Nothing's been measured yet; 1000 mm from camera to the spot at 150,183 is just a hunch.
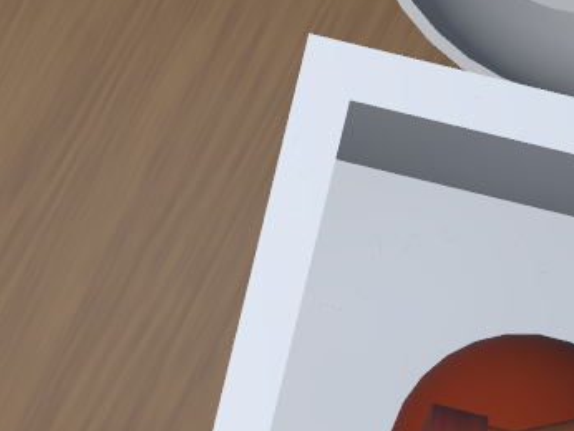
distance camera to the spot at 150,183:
805 mm
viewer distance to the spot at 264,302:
584 mm
